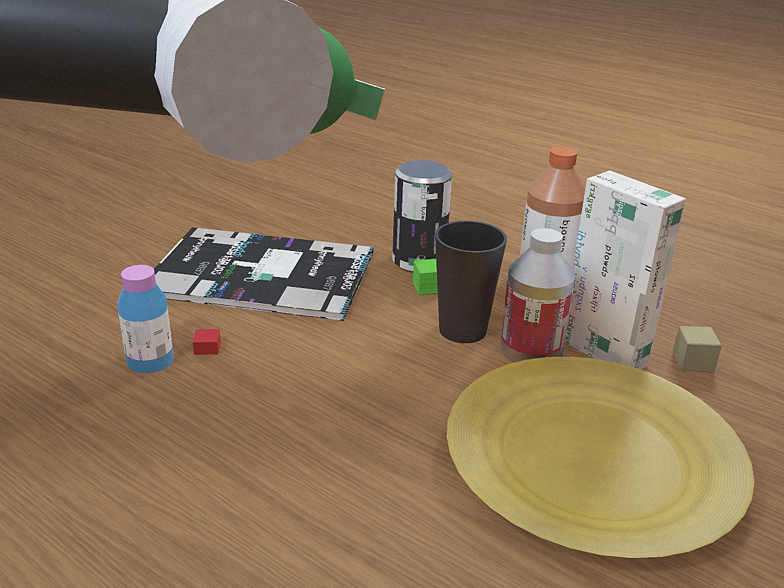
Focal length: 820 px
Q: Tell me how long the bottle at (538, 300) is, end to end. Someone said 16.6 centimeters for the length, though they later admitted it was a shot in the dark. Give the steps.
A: Distance ≈ 79.7 cm
Edges: (531, 358), (547, 228)
Span in pixels = √((547 - 531)² + (358 - 228)²) = 131 px
Actual span = distance × span in pixels / focal length = 79.7 × 131 / 820 = 12.7 cm
